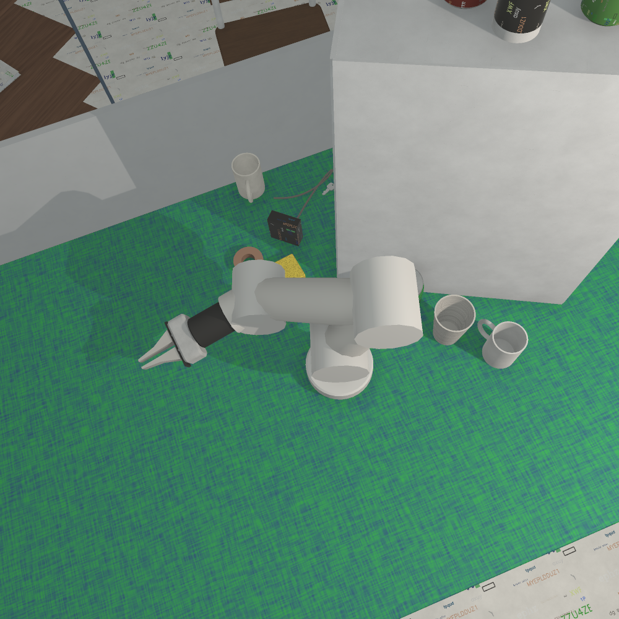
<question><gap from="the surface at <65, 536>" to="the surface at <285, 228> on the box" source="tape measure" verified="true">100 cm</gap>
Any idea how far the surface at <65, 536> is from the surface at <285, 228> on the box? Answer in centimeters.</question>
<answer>100</answer>
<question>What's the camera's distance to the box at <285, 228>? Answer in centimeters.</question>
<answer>168.7</answer>
